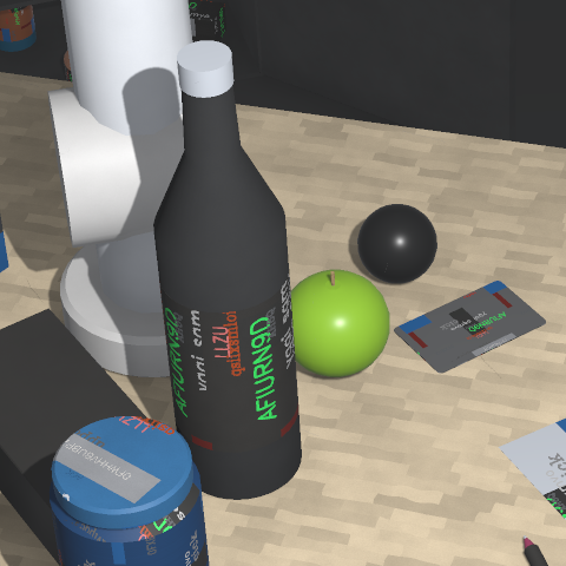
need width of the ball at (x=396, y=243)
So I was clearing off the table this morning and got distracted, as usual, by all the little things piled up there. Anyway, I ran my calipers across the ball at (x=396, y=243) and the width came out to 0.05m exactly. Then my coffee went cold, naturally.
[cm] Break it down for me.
Real span = 5.0 cm, as given
Answer: 5.0 cm
